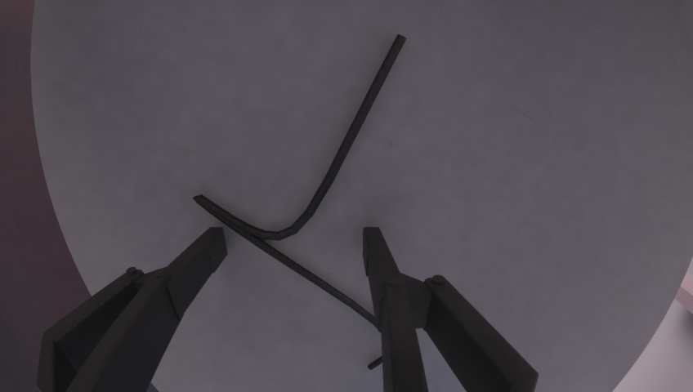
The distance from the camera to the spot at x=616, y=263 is 17 cm.
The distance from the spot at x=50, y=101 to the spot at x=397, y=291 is 24 cm.
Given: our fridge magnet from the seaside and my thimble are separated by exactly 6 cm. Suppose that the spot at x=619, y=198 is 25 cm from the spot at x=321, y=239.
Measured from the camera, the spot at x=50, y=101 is 11 cm away.
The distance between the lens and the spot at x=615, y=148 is 14 cm.
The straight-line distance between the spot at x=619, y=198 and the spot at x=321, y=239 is 25 cm.
